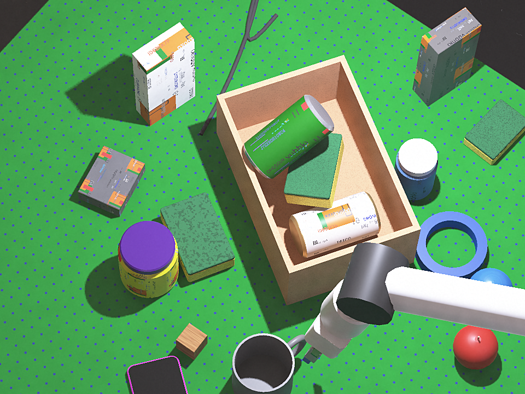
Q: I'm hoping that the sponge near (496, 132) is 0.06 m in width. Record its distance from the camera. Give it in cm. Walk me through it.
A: Real span ≈ 6.0 cm
Edges: (482, 118), (510, 145)
Span in pixels = √((510 − 482)² + (145 − 118)²) = 39 px
Focal length ≈ 2050 px
Distance from the camera = focal length × real span ÷ span in pixels = 2050 × 6.0 ÷ 39 = 315.4 cm
